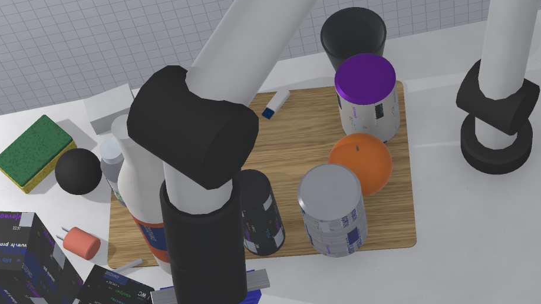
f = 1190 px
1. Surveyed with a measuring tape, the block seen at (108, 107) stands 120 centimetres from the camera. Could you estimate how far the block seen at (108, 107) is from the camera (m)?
1.2
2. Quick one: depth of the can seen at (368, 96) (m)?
1.09
